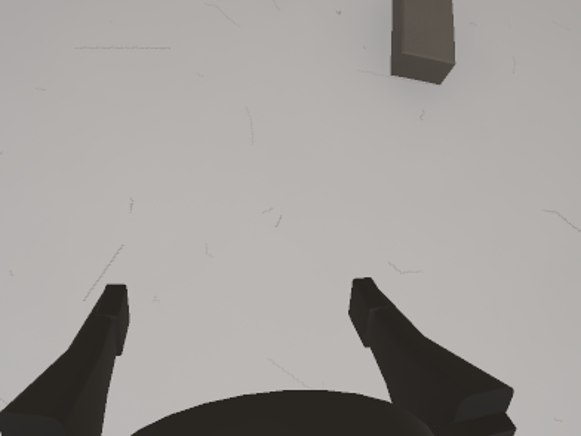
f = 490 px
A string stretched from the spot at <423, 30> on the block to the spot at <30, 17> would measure 19 cm.
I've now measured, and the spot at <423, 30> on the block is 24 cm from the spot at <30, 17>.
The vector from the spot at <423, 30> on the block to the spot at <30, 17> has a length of 24 cm.
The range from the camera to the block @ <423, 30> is 25 cm.
